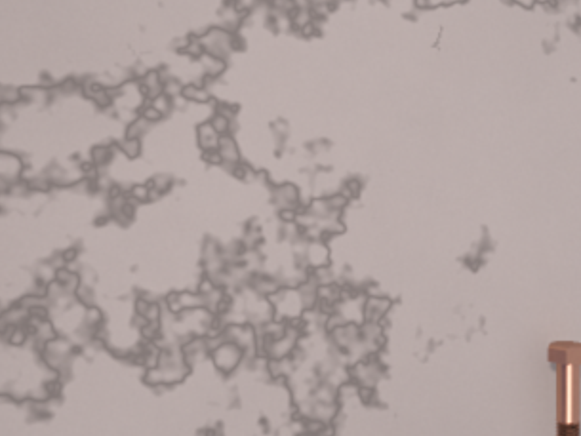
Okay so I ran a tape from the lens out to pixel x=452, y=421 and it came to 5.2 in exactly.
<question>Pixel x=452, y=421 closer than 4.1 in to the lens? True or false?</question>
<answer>false</answer>
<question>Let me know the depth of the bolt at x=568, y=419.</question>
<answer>5 in</answer>
